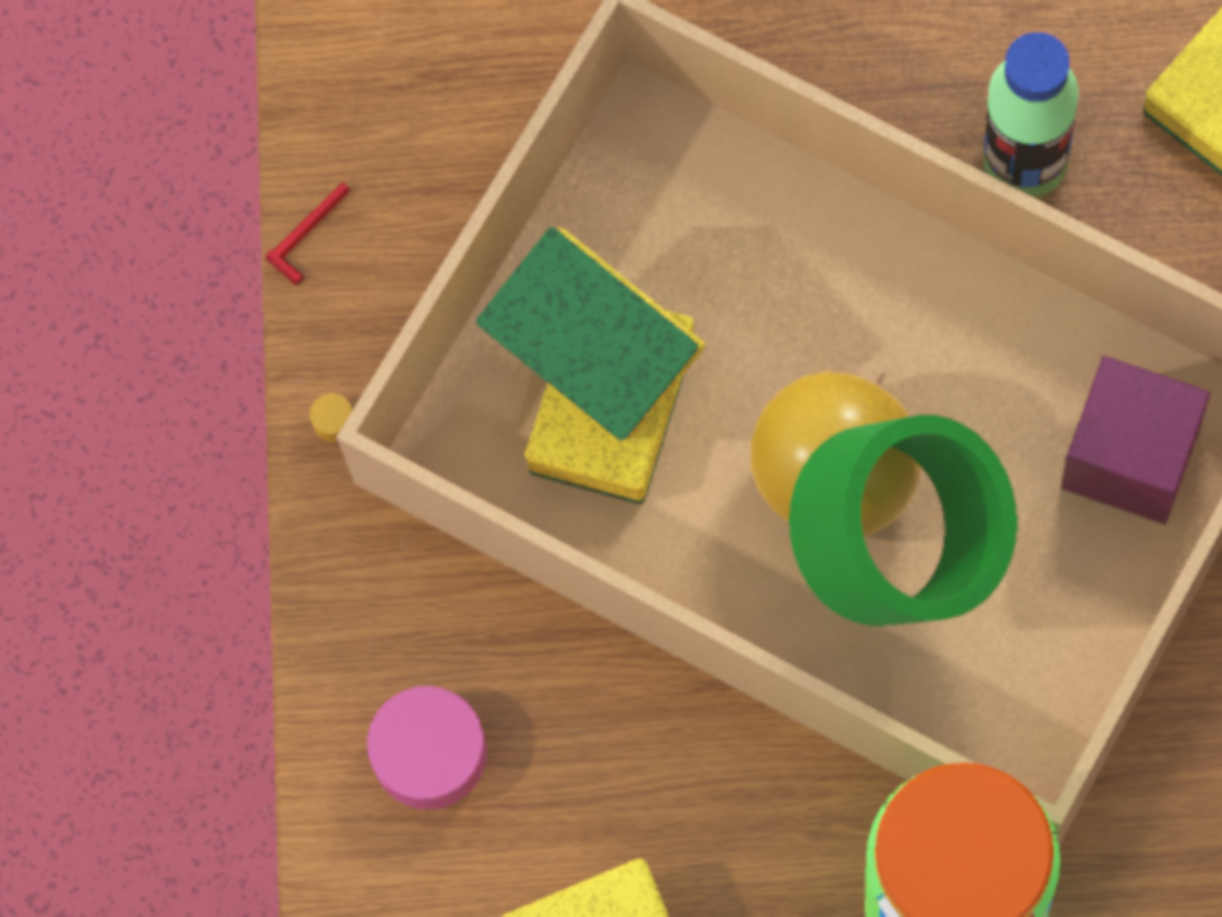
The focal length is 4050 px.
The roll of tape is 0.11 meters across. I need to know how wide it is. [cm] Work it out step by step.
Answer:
Actual size = 11.0 cm, as given
So the width is 11.0 cm.
